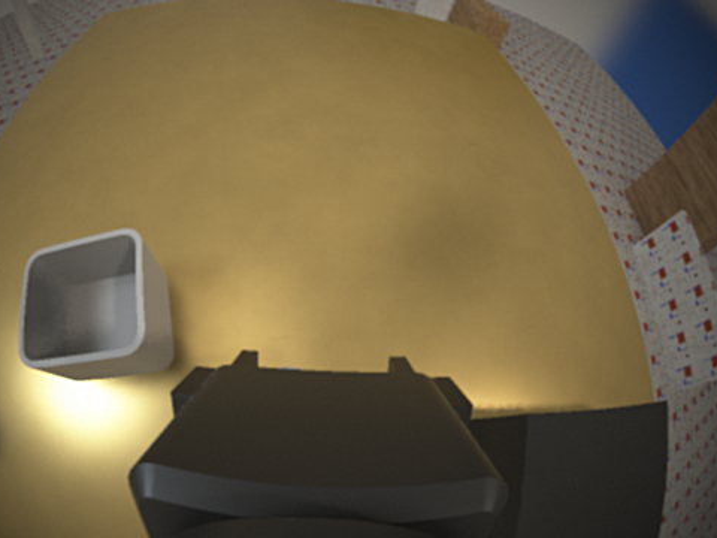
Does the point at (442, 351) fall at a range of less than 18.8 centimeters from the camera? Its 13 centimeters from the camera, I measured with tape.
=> yes
